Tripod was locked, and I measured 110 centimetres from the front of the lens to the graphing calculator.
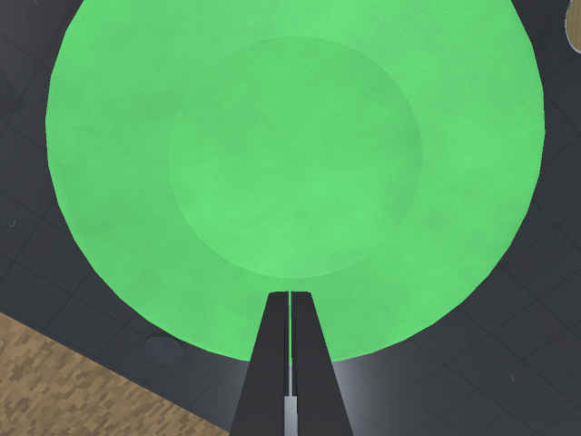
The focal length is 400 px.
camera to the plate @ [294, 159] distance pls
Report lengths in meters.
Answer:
0.197
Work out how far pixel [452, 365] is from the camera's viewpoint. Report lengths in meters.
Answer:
0.266
